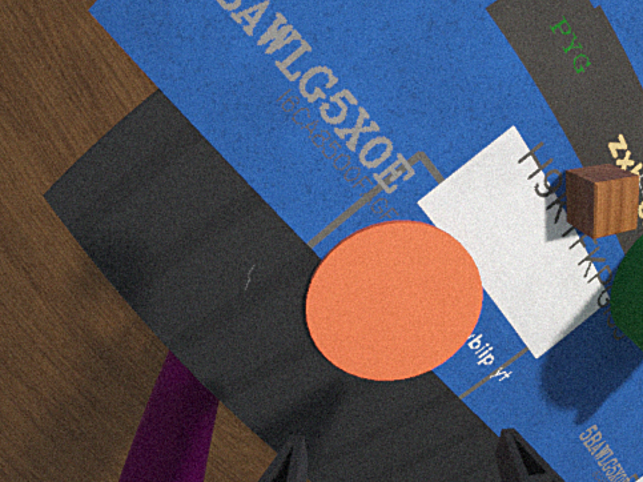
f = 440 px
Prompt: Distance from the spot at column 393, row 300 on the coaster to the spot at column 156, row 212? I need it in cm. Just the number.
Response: 12.1

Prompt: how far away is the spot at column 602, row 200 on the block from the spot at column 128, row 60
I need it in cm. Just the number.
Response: 81.8

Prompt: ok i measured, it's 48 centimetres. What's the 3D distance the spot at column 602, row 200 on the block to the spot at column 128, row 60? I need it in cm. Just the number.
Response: 48

